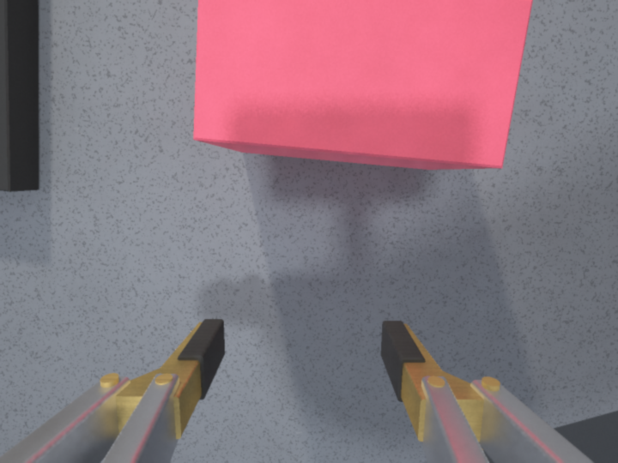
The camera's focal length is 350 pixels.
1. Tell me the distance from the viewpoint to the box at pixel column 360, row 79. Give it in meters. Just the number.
0.122
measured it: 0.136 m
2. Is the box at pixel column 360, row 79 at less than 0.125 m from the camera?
No
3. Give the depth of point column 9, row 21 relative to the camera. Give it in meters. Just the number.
0.204
